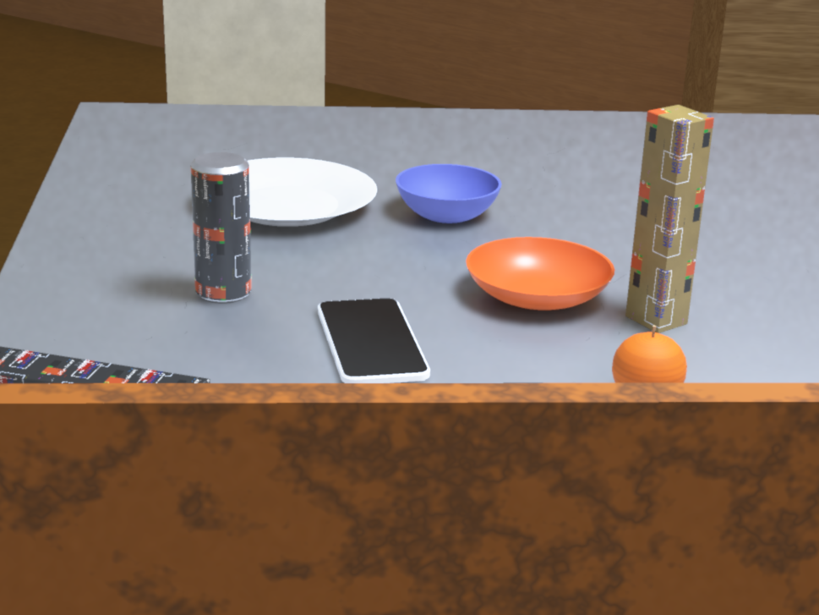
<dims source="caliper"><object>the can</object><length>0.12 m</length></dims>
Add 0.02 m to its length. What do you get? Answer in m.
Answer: 0.14 m
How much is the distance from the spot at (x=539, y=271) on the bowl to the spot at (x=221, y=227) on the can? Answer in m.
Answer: 0.28 m
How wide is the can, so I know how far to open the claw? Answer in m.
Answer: 0.04 m
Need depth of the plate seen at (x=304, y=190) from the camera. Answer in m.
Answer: 1.41 m
